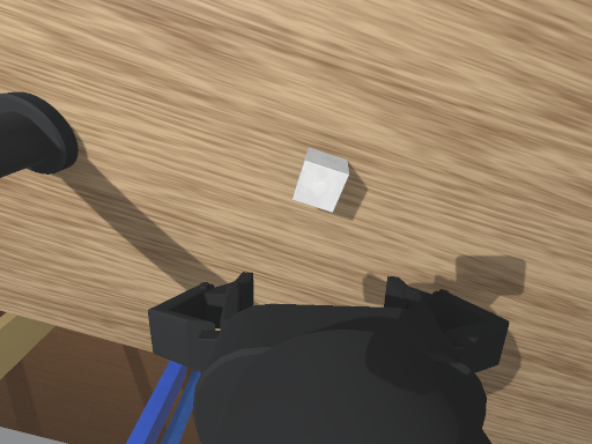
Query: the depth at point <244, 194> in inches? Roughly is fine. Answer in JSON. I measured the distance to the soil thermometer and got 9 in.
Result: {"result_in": 13}
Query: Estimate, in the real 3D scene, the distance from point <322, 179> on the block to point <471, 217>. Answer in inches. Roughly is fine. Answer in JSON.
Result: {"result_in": 7}
